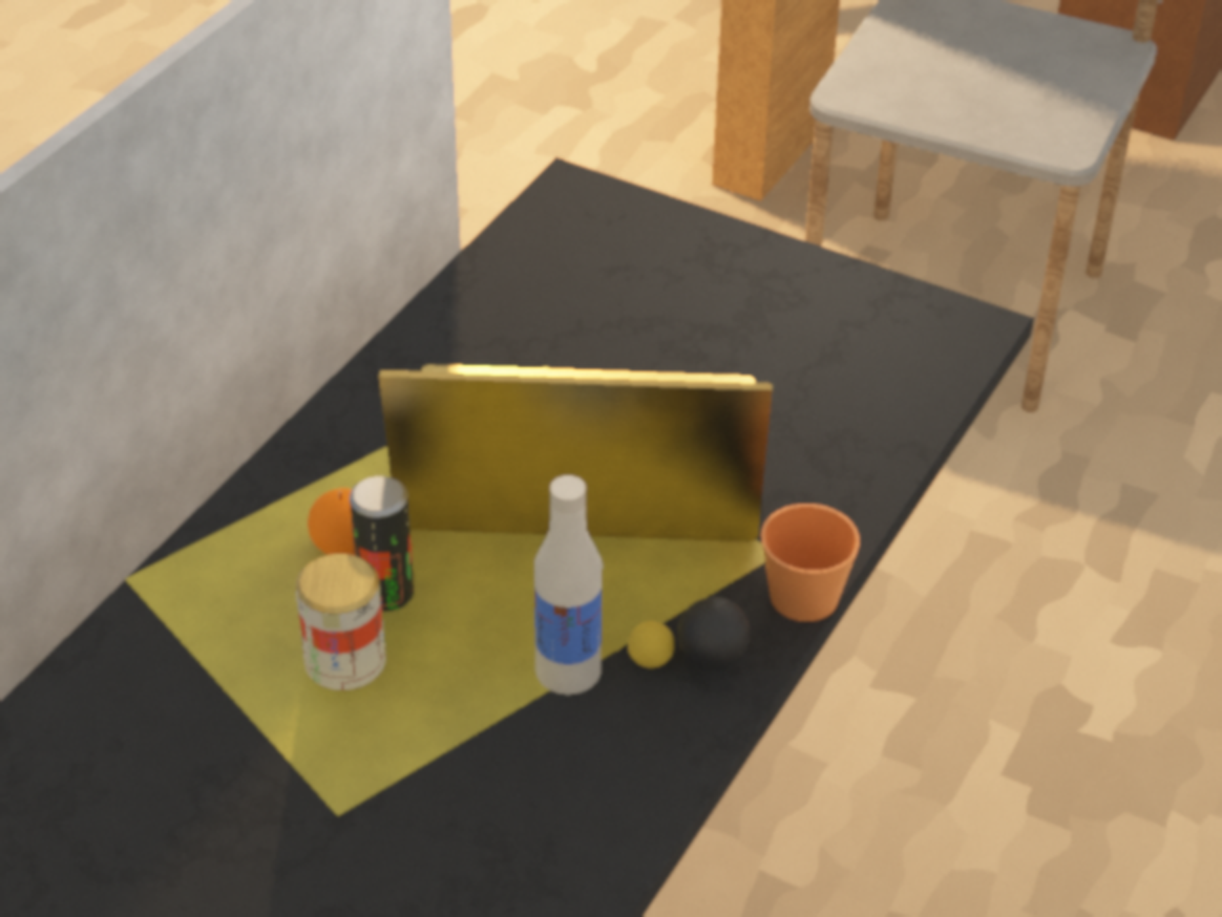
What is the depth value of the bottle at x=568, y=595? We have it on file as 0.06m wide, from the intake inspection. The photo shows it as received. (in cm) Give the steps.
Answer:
Physical size = 6.0 cm (as stated)
Endpoints: (535, 584), (600, 584)
Size in the image = 600 − 535 = 65 px
Focal length ≈ 2200 px
Distance from the camera = focal length × physical size / size in the image = 2200 × 6.0 / 65 = 203.1 cm
